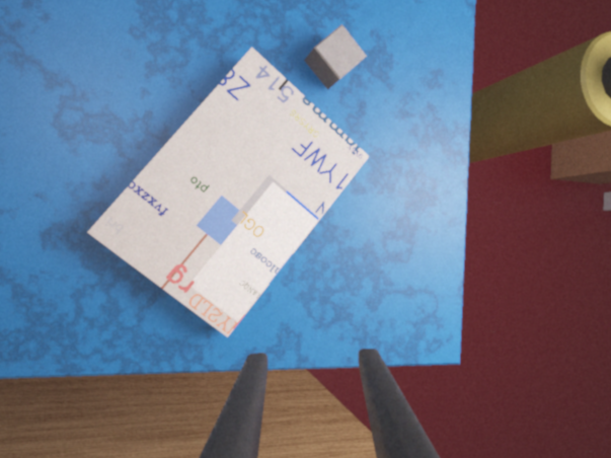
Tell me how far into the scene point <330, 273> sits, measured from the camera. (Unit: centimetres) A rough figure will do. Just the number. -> 39
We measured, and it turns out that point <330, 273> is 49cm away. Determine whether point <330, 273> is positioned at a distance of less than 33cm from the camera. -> no
